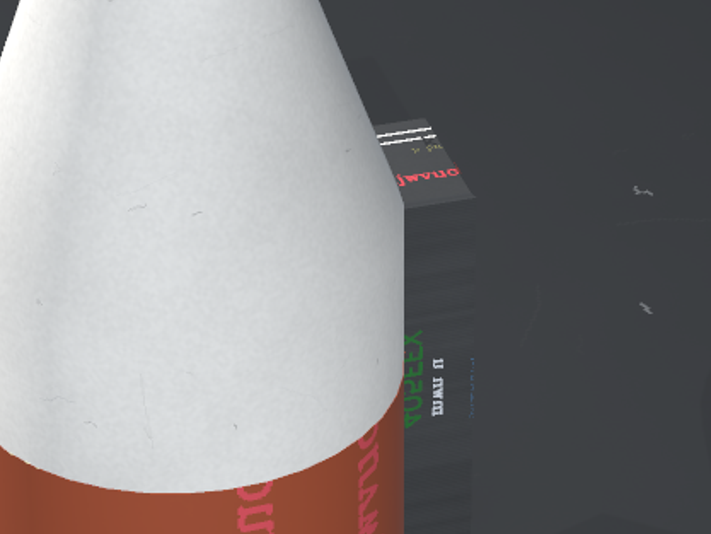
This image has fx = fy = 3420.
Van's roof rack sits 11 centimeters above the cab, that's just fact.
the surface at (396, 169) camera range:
58 centimeters
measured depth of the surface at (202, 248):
42 centimeters
